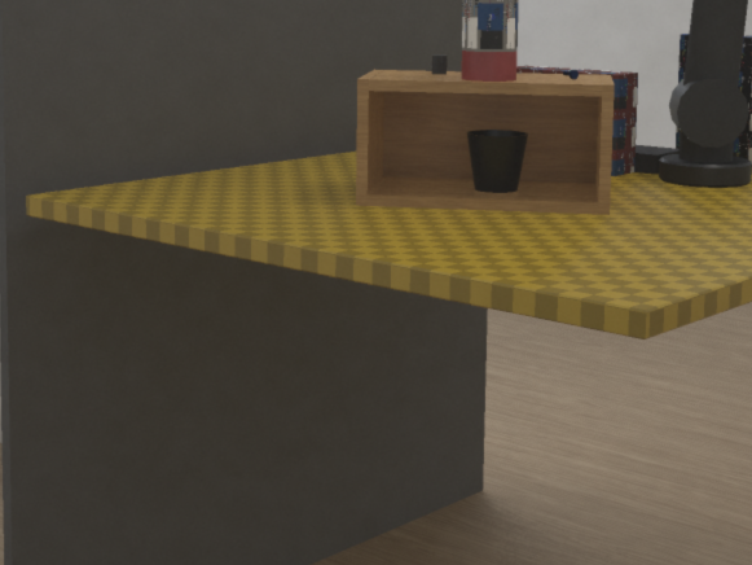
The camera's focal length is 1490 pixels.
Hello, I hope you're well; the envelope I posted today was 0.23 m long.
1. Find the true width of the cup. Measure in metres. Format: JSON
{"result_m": 0.07}
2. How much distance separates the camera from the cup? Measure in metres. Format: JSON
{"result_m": 2.07}
